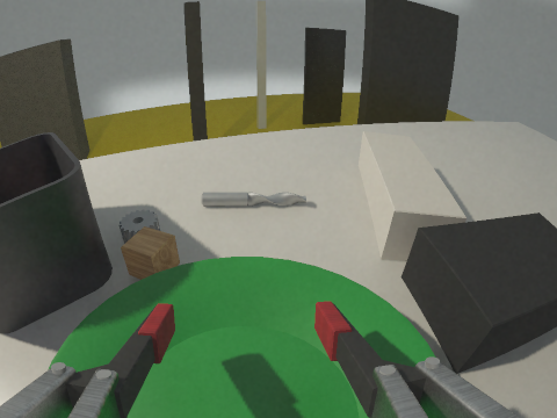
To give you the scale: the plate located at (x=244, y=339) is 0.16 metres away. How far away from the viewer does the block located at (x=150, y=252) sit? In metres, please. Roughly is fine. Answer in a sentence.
The camera is 0.18 metres from the block located at (x=150, y=252).

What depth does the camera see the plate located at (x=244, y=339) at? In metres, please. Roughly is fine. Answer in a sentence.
It's 0.16 metres.

